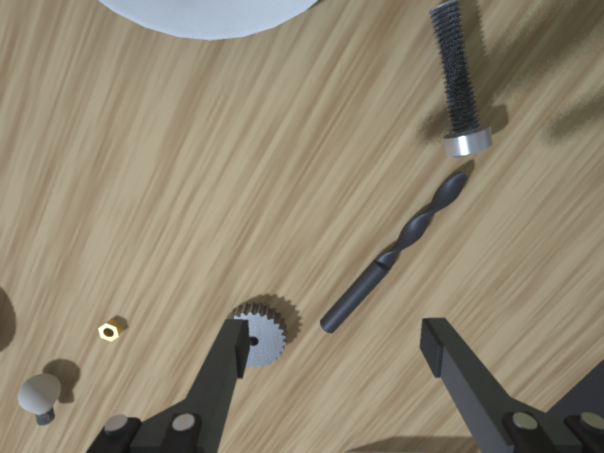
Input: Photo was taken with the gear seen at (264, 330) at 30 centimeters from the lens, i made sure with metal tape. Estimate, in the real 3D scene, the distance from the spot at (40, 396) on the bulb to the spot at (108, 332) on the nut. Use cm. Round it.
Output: 8 centimeters
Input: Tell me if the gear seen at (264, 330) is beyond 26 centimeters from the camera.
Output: Yes
